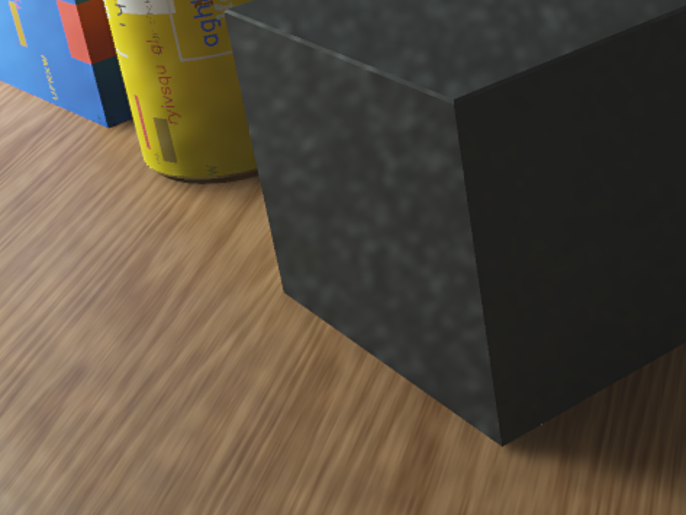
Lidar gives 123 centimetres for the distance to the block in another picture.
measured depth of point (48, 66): 60 centimetres.
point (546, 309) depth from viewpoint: 33 centimetres.
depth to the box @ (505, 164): 31 centimetres.
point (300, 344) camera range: 40 centimetres.
